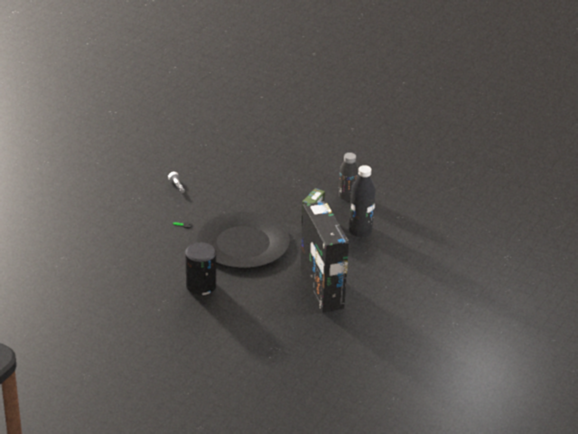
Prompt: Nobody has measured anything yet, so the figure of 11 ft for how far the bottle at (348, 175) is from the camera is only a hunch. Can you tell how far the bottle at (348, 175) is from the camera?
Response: Approximately 12.4 ft.

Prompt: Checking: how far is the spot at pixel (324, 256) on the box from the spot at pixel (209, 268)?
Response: I get 0.9 ft.

